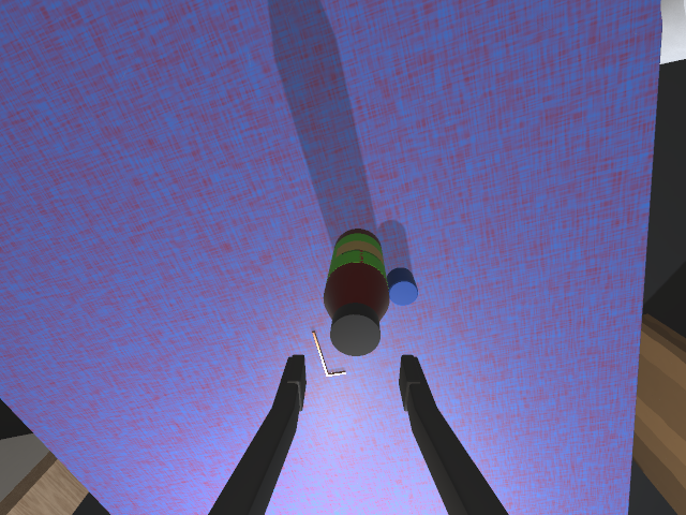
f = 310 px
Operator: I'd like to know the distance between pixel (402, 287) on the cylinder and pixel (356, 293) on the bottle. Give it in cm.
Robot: approx. 10.1 cm
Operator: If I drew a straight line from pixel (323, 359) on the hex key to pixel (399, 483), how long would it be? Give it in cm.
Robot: approx. 24.6 cm
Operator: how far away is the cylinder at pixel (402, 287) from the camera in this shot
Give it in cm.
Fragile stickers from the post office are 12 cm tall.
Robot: approx. 28.5 cm
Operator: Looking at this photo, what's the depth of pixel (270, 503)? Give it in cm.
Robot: approx. 47.9 cm
